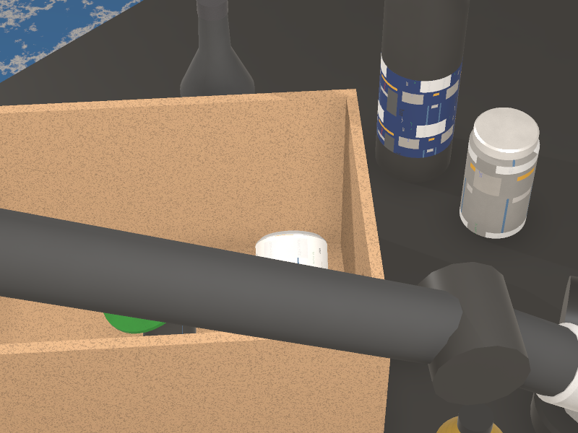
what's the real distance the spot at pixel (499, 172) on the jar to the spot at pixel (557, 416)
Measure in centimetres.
26.5 cm

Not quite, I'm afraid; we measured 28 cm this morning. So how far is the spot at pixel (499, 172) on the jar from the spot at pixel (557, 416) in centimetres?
28 cm

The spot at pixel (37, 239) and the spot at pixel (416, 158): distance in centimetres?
88.4 cm

